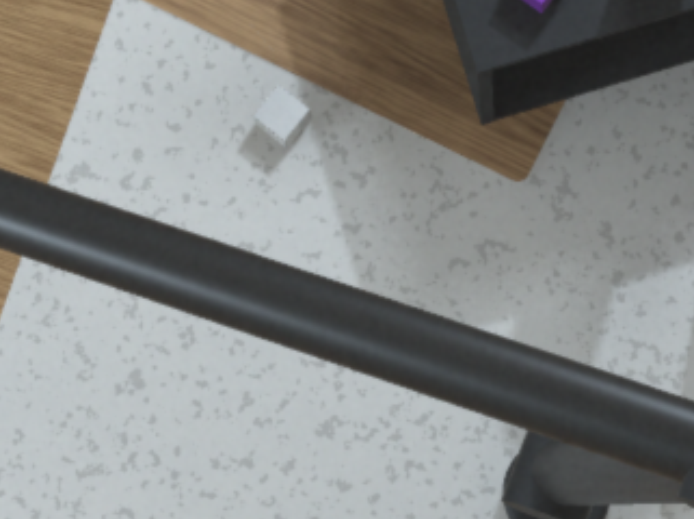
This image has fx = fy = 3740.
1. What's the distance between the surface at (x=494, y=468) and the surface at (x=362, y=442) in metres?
0.1
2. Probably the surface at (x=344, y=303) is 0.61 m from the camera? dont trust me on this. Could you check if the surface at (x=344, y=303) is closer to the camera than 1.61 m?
nope
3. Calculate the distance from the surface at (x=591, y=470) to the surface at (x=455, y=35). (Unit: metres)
0.54
